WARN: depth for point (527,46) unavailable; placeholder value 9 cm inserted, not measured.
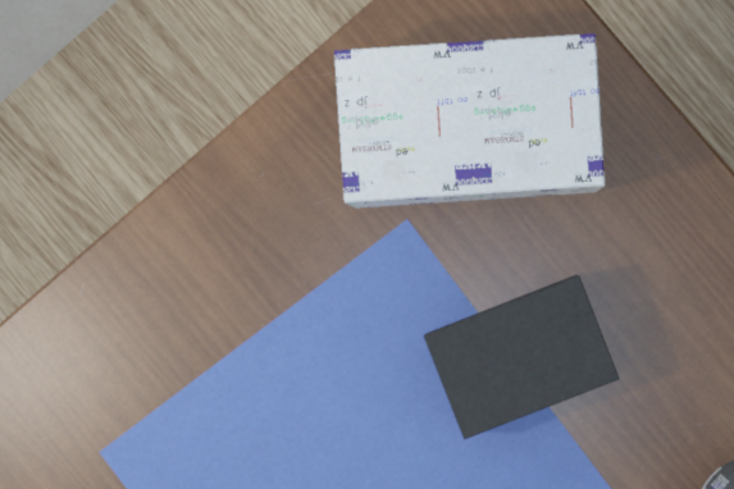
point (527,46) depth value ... 84 cm
